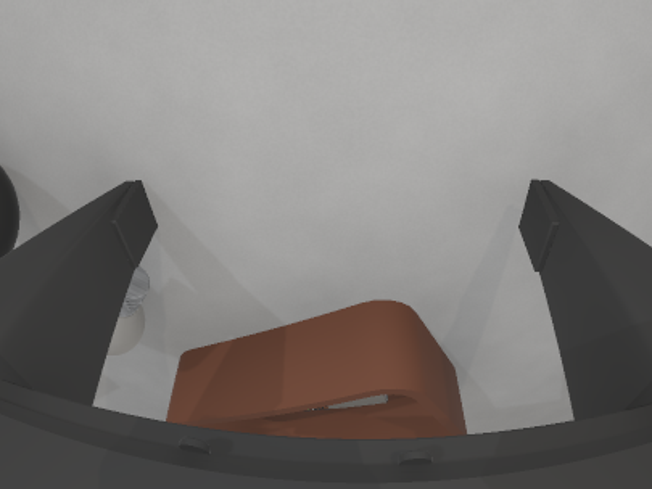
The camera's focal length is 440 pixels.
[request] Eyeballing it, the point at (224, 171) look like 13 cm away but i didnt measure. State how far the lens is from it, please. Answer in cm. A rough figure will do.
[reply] ~12 cm
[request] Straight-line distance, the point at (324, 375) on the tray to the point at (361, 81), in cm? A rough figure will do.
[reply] ~9 cm
